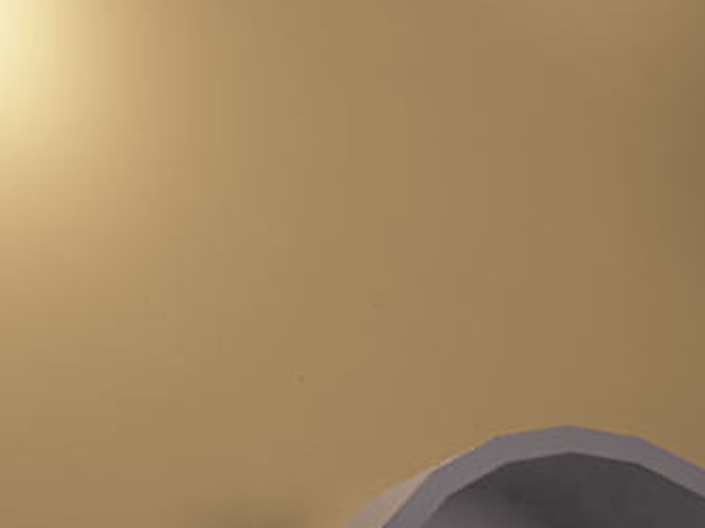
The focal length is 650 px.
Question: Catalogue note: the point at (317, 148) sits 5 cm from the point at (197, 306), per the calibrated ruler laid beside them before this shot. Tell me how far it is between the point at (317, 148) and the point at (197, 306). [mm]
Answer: 50

